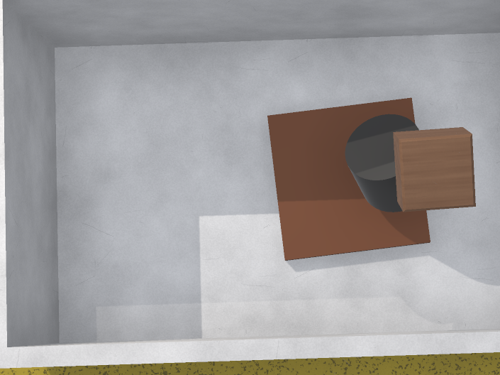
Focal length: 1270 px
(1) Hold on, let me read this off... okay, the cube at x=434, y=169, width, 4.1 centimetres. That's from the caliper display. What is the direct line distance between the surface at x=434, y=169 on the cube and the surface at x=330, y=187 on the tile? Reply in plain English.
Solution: Between the surface at x=434, y=169 on the cube and the surface at x=330, y=187 on the tile, the distance is 10.8 centimetres.
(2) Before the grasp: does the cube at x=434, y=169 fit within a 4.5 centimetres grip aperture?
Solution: Yes
